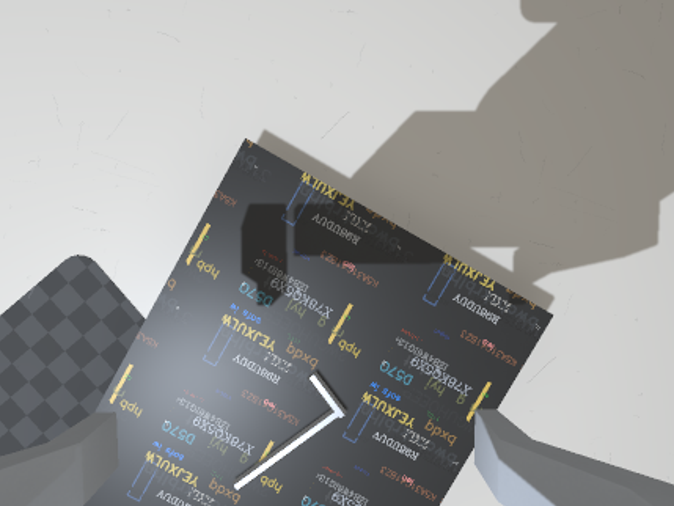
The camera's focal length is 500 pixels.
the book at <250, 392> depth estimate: 228 mm
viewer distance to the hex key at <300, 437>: 225 mm
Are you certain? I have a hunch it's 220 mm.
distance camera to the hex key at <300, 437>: 225 mm
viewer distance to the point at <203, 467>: 229 mm
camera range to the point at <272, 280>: 227 mm
